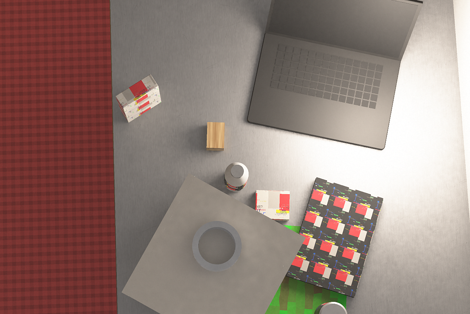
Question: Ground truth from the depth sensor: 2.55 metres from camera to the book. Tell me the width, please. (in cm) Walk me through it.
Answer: Distance = 255.0 cm (as stated)
Edges: (301, 226), (368, 247)
Apparent size = √((368 - 301)² + (247 - 226)²) = 70 px
Focal length ≈ 1060 px
Real size = distance · apparent size / focal length = 255.0 · 70 / 1060 = 16.8 cm
